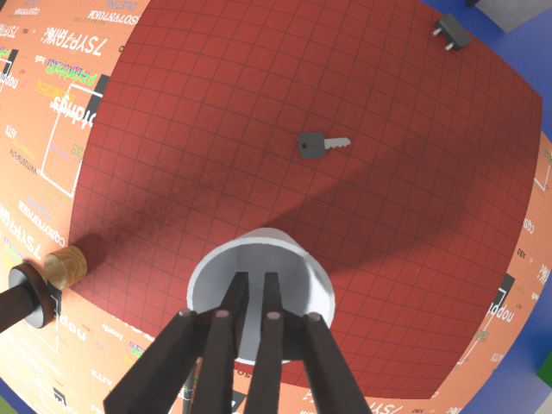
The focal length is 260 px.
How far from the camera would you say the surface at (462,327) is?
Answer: about 22 cm
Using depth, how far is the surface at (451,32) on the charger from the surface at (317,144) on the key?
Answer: about 19 cm
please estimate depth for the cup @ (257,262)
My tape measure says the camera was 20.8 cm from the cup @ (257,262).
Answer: 20.8 cm
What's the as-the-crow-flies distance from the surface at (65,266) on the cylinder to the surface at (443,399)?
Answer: about 49 cm
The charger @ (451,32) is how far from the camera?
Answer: about 17.1 cm
